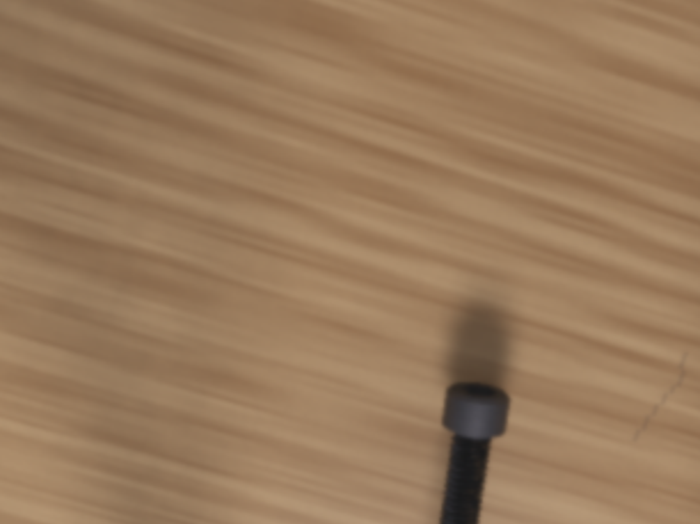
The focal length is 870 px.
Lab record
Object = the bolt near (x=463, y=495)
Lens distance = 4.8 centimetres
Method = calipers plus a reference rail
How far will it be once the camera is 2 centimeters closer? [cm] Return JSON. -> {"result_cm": 2.8}
